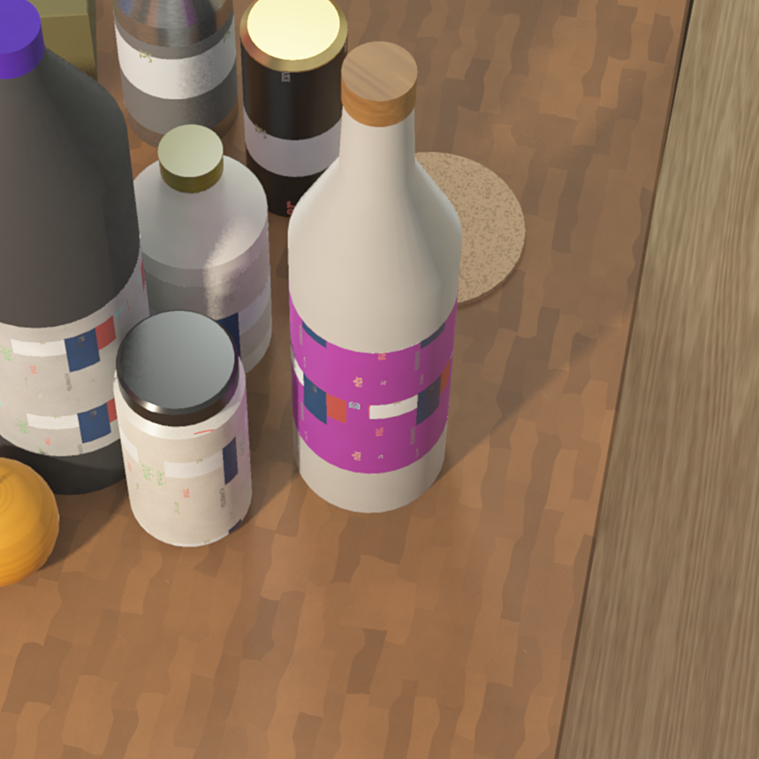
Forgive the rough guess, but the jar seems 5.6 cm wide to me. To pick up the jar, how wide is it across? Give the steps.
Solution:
Distance from the camera ~ 110.4 cm
Edges: (121, 437), (247, 418)
Size in pixels = sqrt((247 - 121)**2 + (437 - 418)**2) = 127 px
Focal length ~ 2410 px
Physical size = distance from the camera * size in pixels / focal length = 110.4 * 127 / 2410 = 5.8 cm
